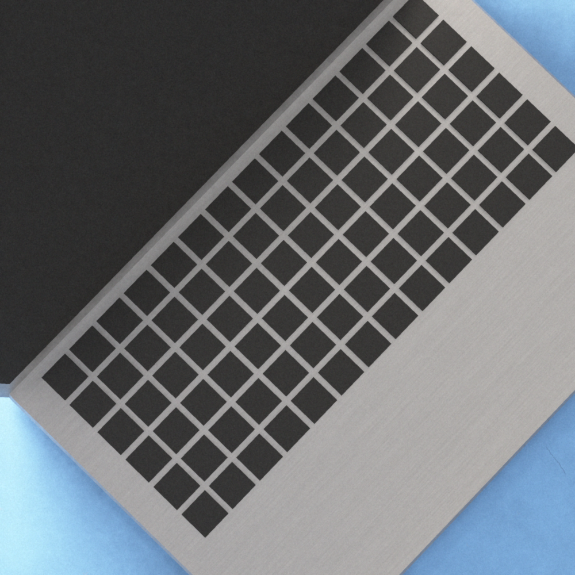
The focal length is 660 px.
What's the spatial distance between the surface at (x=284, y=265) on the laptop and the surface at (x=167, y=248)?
5.8 centimeters
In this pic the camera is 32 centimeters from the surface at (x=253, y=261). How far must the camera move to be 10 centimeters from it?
22 centimeters
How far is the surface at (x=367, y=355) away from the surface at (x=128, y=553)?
15.4 centimeters
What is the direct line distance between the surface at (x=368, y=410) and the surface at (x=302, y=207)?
10.3 centimeters
